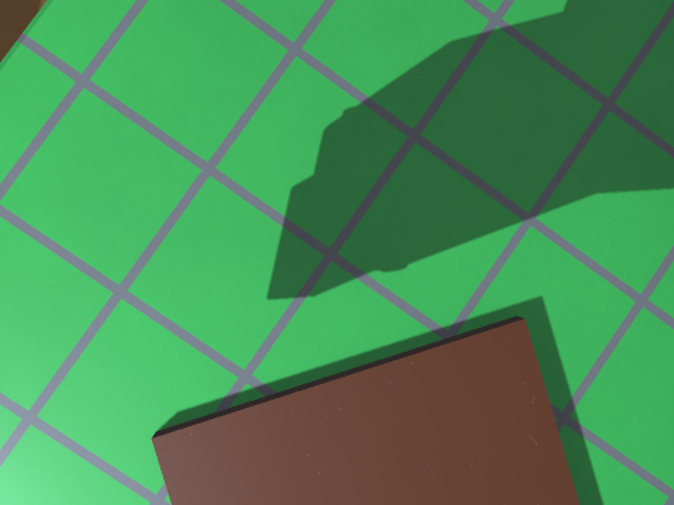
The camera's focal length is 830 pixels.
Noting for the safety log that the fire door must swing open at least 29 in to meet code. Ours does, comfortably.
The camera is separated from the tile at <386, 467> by 9 in.
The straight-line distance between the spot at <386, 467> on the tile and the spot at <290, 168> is 3 in.
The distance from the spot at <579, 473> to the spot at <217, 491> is 4 in.
